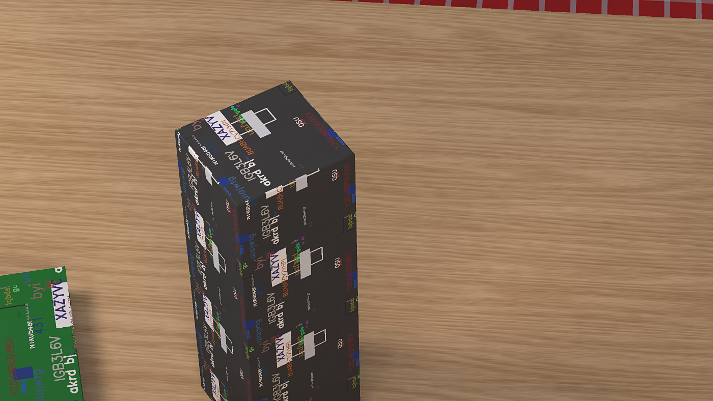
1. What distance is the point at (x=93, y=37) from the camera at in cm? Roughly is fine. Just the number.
158
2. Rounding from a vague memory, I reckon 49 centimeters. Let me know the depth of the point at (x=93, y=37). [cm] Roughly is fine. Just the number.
158
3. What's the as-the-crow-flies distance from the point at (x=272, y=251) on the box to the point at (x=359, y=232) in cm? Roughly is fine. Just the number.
25
